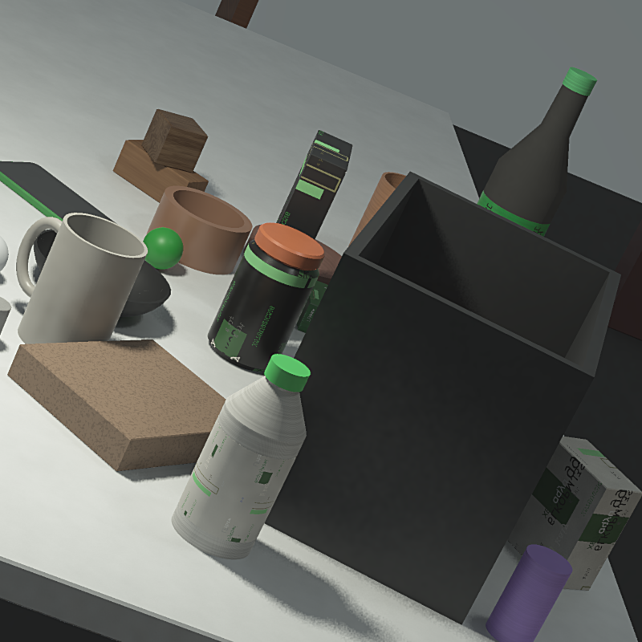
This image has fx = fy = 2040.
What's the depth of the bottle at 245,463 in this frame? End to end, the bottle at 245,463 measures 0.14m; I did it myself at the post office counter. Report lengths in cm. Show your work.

Physical span = 14.0 cm (given)
Edge pixels: (203, 550), (293, 359)
Span in pixels = sqrt((293 - 203)^2 + (550 - 359)^2) = 211 px
Distance = focal length * physical span / span in pixels = 2040 * 14.0 / 211 = 135.4 cm
